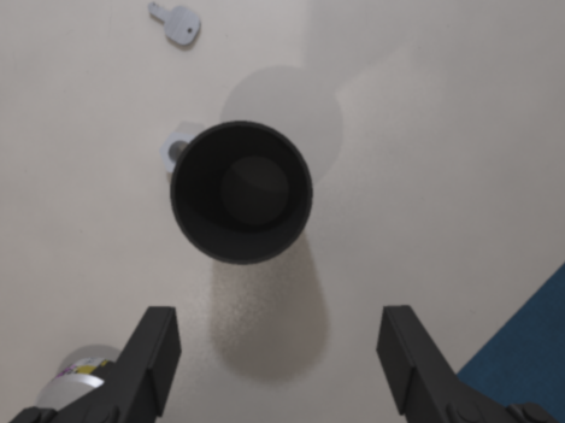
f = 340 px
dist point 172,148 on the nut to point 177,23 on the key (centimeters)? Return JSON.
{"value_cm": 10.1}
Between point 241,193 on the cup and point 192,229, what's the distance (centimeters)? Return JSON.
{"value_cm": 7.3}
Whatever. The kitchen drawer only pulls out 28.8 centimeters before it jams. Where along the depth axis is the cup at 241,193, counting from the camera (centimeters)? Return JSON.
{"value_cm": 28.6}
